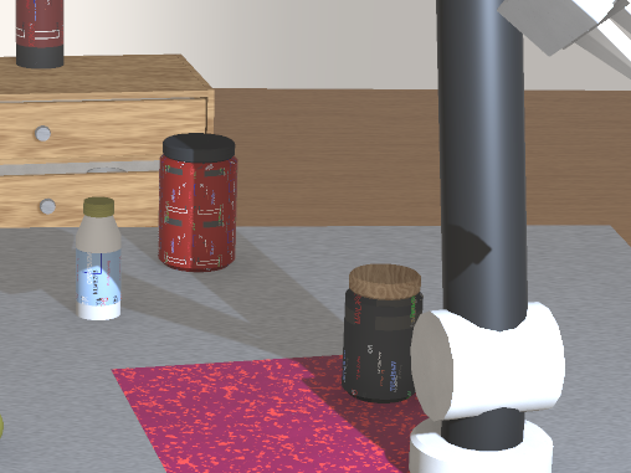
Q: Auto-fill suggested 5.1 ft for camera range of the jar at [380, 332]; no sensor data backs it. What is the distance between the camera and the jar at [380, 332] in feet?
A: 6.2 ft from the camera.
